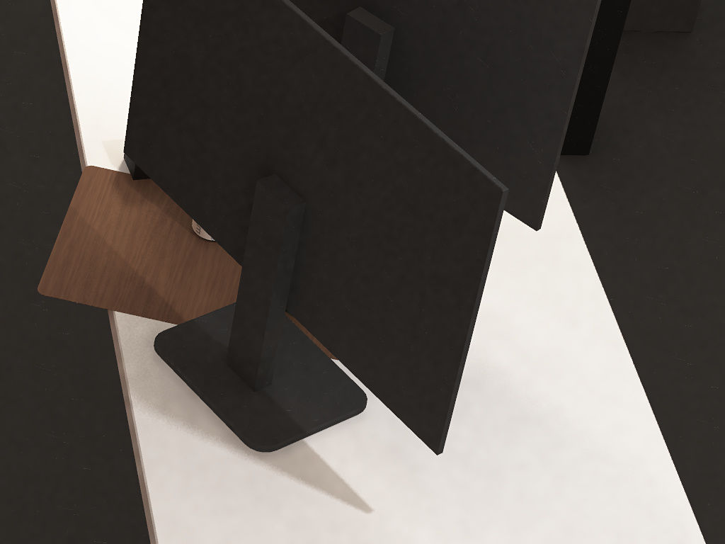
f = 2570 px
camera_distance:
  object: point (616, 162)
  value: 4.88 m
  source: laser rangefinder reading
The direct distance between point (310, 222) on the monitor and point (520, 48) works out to 0.36 m.
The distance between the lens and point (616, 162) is 4.88 m.
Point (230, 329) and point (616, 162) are 1.9 m apart.
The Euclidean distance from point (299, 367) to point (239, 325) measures 0.11 m.
